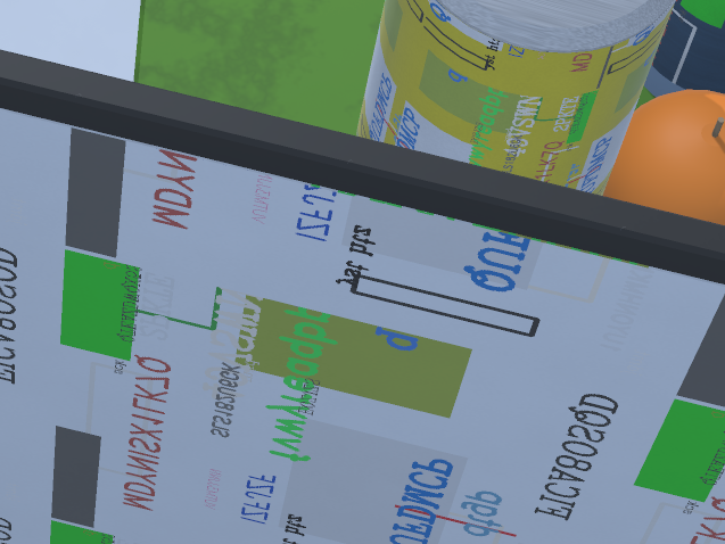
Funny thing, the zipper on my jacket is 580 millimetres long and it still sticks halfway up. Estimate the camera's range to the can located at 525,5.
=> 652 millimetres
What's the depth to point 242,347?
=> 564 millimetres
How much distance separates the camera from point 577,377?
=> 546 millimetres
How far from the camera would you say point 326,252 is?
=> 525 millimetres
